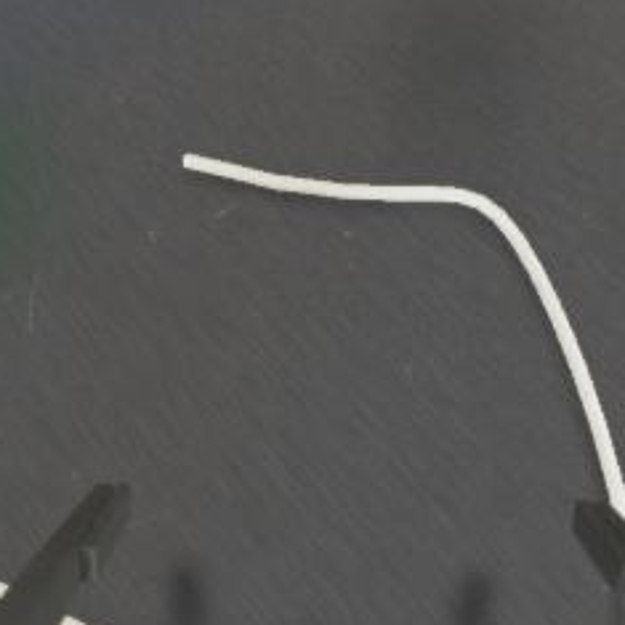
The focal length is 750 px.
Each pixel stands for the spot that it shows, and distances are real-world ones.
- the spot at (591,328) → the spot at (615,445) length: 3.5 cm.
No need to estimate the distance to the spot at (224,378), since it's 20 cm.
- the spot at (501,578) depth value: 17.6 cm.
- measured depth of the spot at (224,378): 20 cm.
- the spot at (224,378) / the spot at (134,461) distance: 3.3 cm.
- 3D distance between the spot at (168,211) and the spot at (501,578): 14.1 cm.
